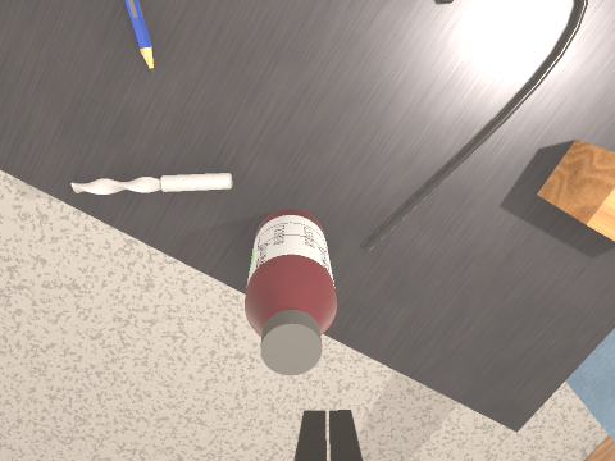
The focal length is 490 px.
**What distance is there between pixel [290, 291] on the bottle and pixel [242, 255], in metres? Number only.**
0.122

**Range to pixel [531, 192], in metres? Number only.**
0.359

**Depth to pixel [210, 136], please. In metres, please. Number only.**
0.336

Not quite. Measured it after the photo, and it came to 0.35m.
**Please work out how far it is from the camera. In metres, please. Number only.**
0.35

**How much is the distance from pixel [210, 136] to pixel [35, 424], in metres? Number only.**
1.366

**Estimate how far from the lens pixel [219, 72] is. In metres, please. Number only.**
0.335

